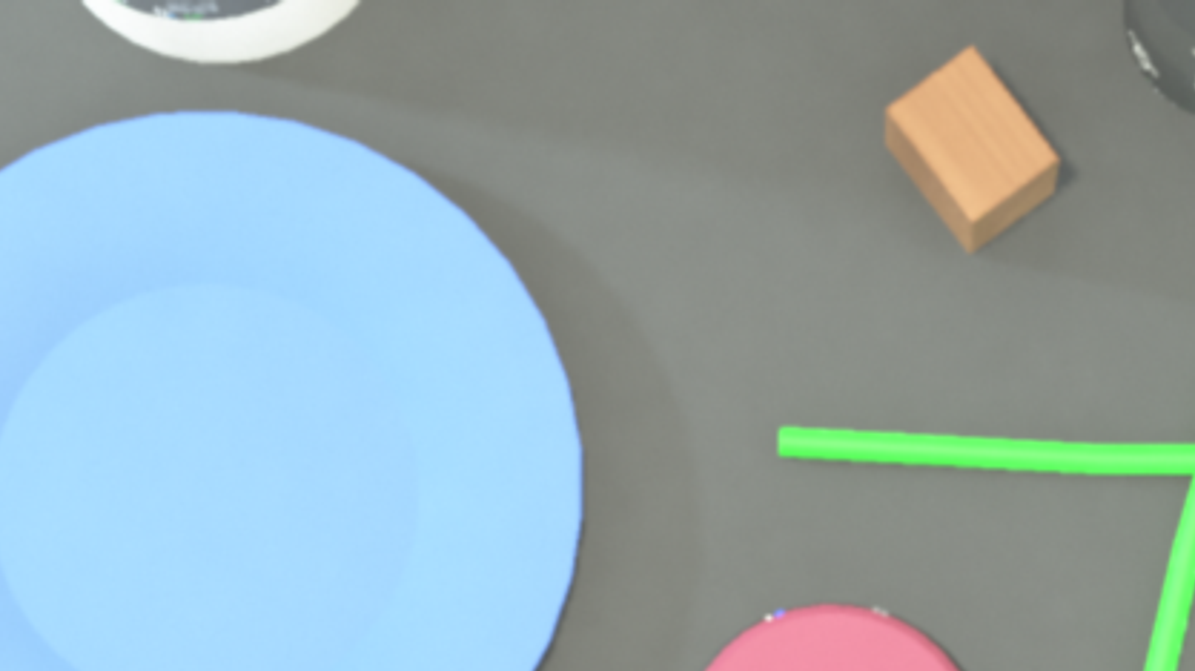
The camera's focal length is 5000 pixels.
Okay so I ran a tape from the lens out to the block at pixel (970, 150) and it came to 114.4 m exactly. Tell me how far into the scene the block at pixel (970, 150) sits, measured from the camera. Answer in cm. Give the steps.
114.4 m can't be right, so I'll go by the picture.
Actual size ≈ 3.0 cm
Endpoints: (921, 187), (1022, 110)
Apparent size = √((1022 − 921)² + (187 − 110)²) = 127 px
Depth = focal length × actual size / apparent size = 5000 × 3.0 / 127 = 118.1 cm
